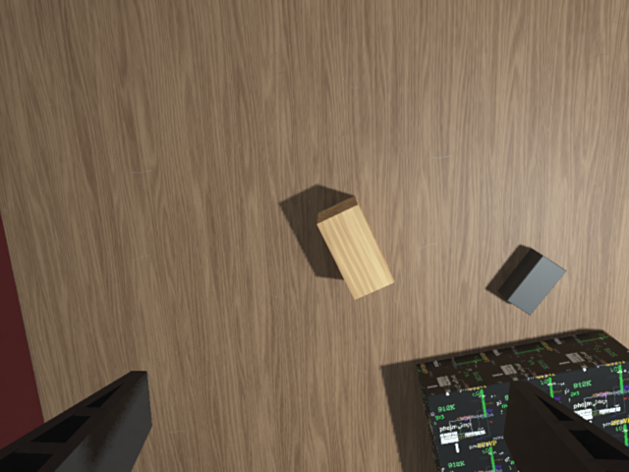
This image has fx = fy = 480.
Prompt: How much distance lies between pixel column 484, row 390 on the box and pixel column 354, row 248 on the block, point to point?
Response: 17.3 centimetres.

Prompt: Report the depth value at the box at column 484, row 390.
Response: 42.3 centimetres.

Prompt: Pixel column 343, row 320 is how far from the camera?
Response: 47.4 centimetres.

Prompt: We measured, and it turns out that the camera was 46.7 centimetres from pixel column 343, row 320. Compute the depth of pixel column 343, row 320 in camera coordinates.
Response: 46.7 centimetres.

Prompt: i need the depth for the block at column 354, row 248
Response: 39.9 centimetres.

